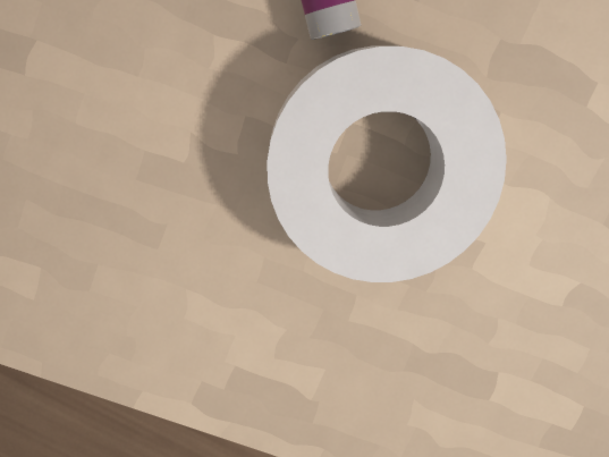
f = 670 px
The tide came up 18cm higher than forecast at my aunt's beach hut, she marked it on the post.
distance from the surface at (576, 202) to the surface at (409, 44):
7.1cm
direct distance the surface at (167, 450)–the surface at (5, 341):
6.6cm
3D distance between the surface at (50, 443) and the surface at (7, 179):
9.4cm
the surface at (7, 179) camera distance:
20.2cm
